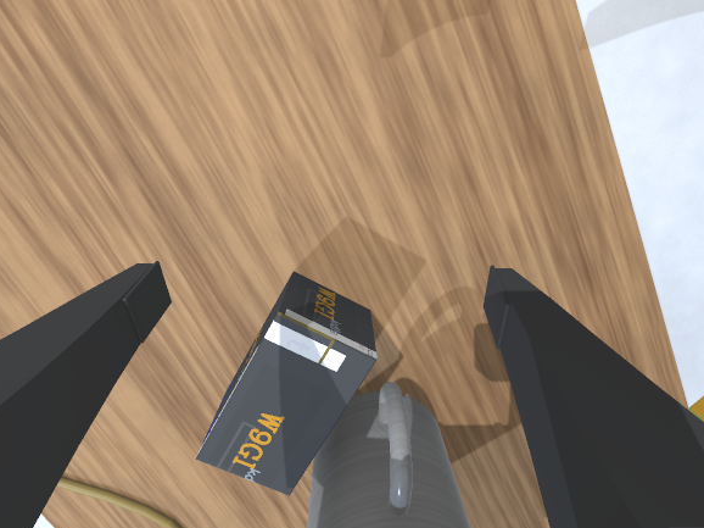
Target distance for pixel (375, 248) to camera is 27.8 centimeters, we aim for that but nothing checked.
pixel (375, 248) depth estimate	24.7 centimeters.
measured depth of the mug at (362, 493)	20.8 centimeters.
